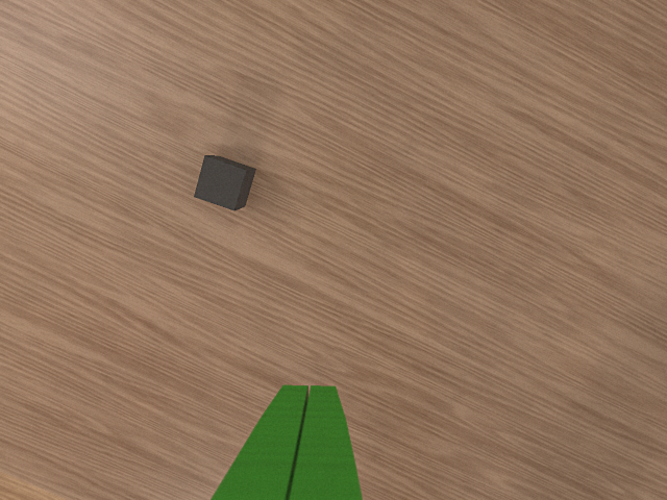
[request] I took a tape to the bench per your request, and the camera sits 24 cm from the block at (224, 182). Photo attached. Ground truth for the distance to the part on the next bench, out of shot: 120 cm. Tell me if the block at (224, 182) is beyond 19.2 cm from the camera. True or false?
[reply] True
